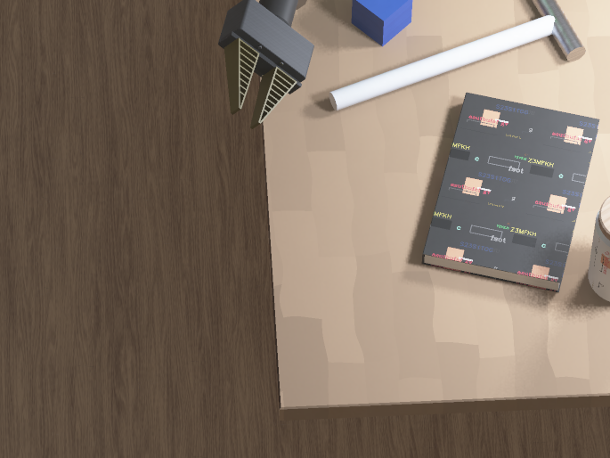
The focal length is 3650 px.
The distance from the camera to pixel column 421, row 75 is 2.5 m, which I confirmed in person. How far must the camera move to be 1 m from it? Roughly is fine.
That would be 1.5 m.

